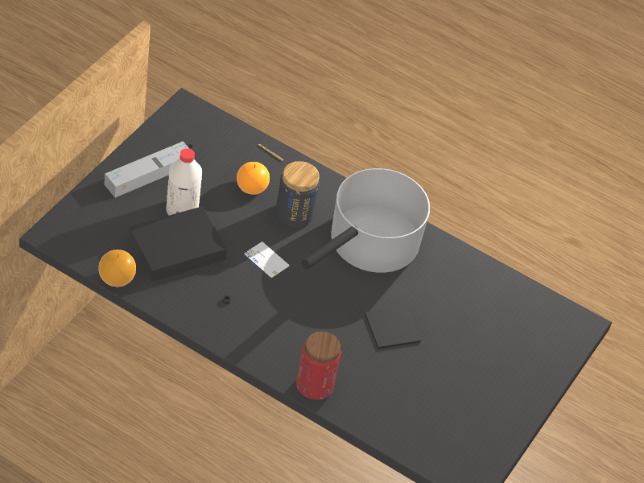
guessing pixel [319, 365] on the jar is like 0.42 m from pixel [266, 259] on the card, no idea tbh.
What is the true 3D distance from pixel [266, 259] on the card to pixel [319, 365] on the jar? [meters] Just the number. 0.39
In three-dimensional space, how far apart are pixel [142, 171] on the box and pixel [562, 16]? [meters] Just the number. 2.06
